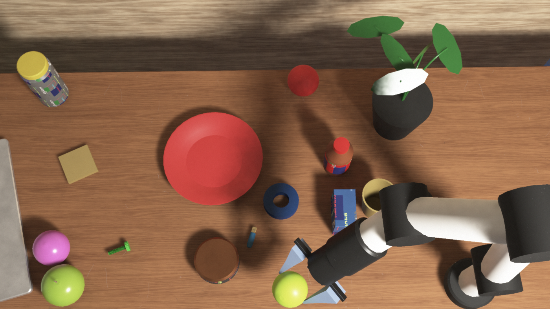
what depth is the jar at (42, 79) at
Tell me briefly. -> Roughly 1.185 meters.
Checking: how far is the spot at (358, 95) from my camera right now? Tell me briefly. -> Roughly 1.304 meters from the viewpoint.
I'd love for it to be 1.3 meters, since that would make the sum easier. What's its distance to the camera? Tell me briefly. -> Estimated at 1.304 meters.
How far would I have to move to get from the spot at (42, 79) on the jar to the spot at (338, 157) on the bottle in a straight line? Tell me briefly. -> Just about 0.593 meters.
